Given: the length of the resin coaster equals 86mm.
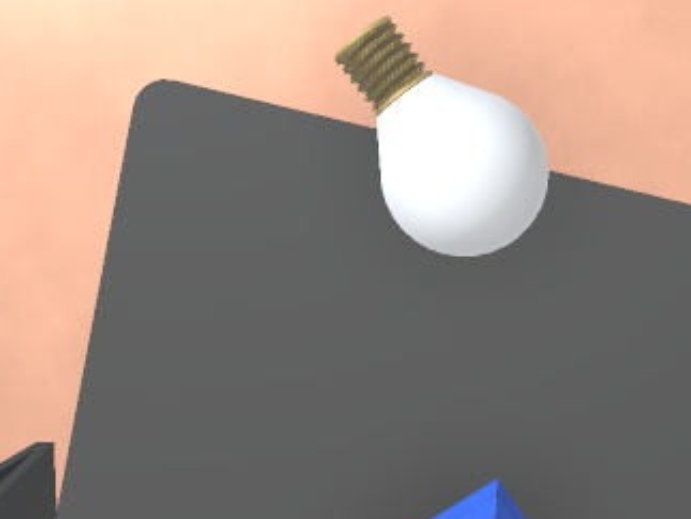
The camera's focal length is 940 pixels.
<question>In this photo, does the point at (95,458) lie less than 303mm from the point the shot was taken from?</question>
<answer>no</answer>
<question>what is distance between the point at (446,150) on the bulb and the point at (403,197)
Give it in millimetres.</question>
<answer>~23mm</answer>
